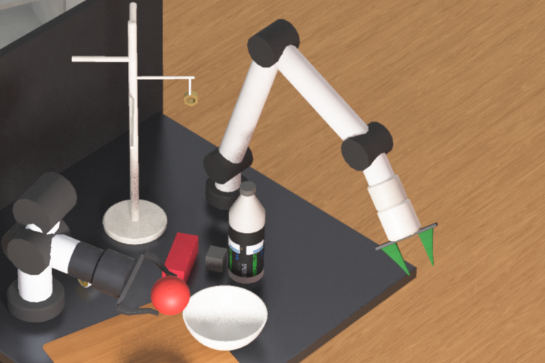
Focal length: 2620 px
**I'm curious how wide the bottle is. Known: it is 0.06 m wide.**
0.06 m

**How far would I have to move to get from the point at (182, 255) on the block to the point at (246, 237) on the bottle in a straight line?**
Around 0.13 m

